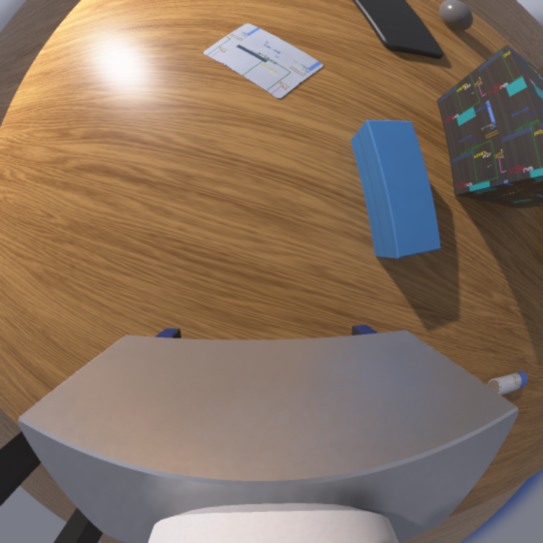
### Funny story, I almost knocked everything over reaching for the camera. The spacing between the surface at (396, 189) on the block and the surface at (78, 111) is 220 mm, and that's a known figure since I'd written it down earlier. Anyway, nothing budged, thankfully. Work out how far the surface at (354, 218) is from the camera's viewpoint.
125 mm

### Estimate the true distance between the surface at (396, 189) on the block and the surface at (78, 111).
220 mm

